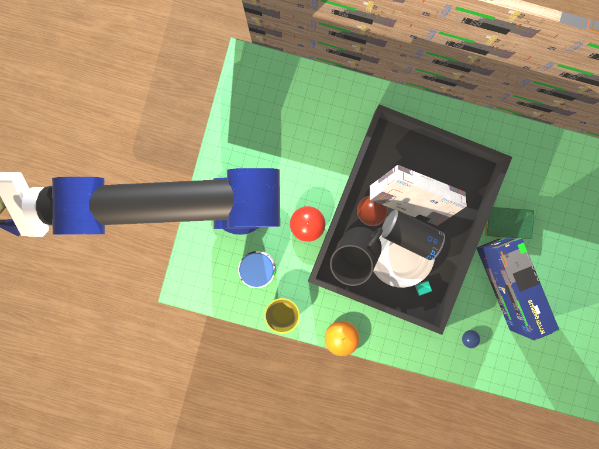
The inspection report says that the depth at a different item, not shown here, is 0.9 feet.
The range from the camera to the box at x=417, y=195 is 8 feet.
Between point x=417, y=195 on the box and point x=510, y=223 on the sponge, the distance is 0.8 feet.
